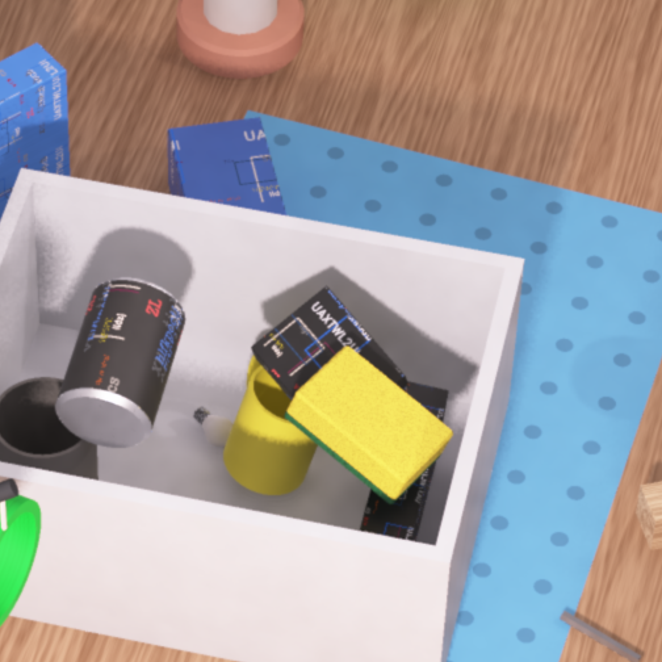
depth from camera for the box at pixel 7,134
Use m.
2.7
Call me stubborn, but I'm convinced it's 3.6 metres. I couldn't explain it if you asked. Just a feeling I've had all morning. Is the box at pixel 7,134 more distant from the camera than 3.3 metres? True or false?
false
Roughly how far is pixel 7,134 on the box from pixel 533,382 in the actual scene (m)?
0.5
